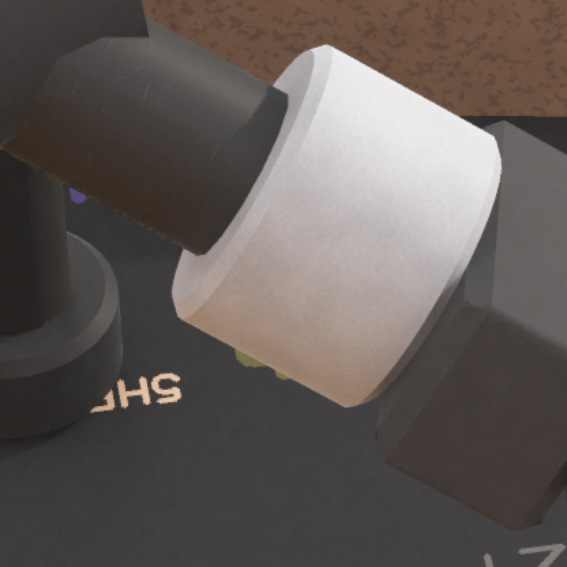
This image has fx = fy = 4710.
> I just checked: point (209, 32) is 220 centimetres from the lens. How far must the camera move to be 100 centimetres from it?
That would be 120 centimetres.
